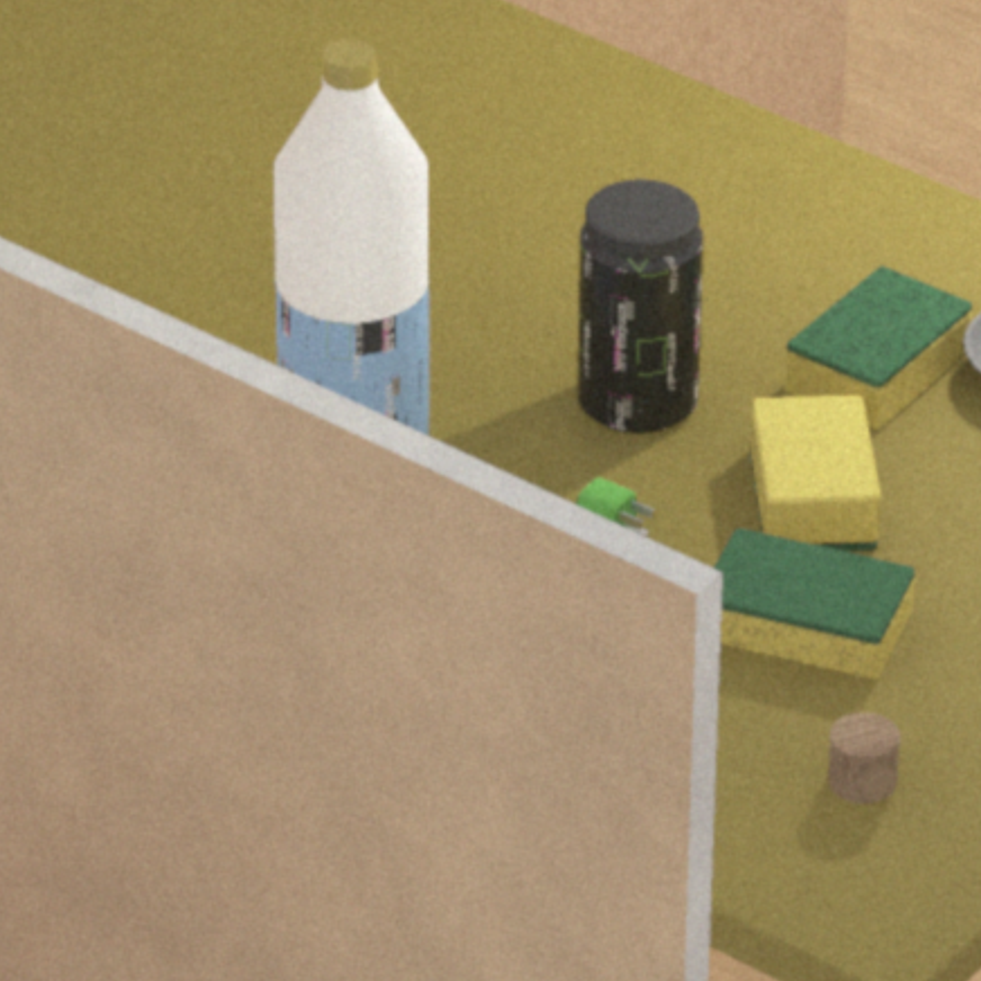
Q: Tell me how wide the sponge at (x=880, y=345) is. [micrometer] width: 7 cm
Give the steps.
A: Physical span = 7.0 cm (your figure)
There's nothing to calculate: the width is 7.0 cm.
